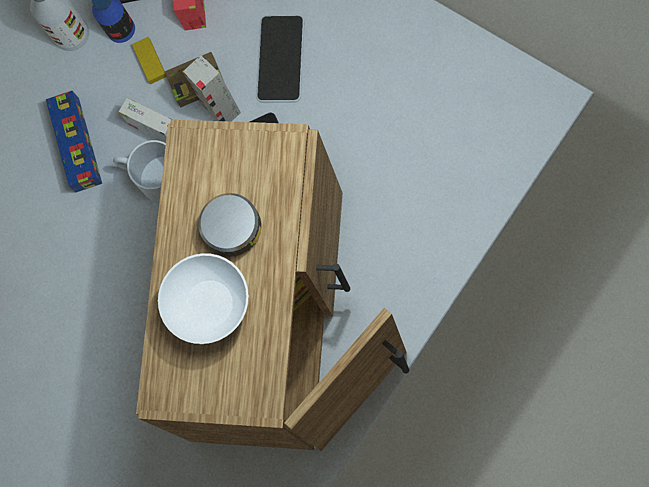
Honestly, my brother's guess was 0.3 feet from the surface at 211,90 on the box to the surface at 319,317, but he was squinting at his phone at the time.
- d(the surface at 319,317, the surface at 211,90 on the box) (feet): 1.3
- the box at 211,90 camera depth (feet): 7
